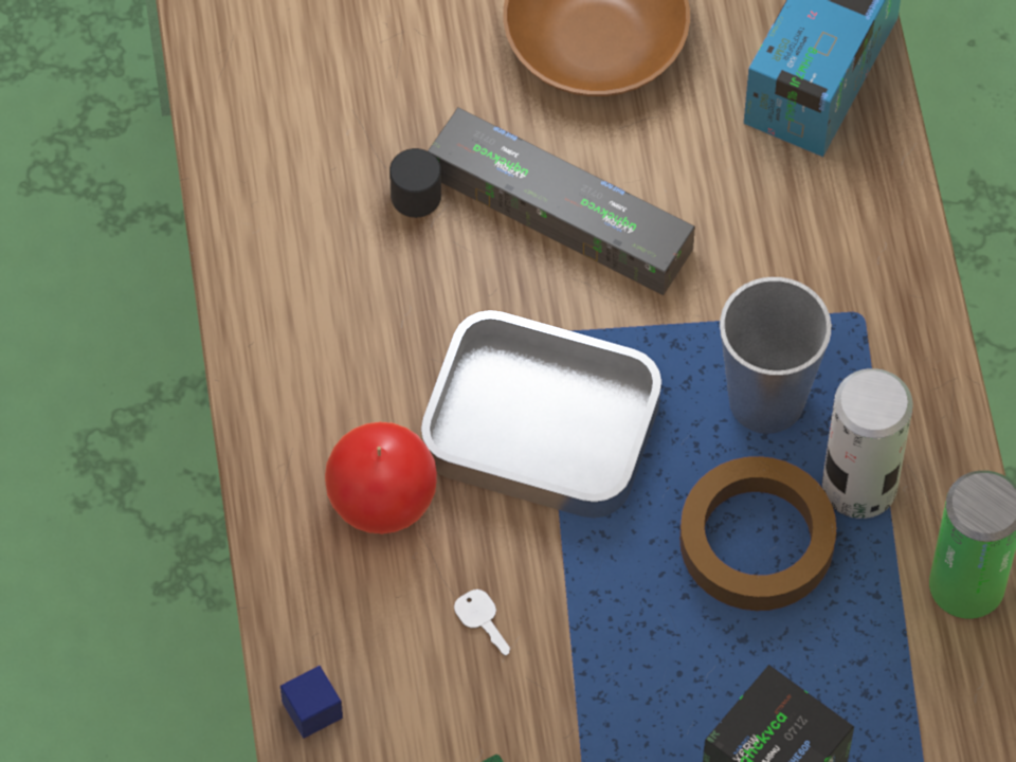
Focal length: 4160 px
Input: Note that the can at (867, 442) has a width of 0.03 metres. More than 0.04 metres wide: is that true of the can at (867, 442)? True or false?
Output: false
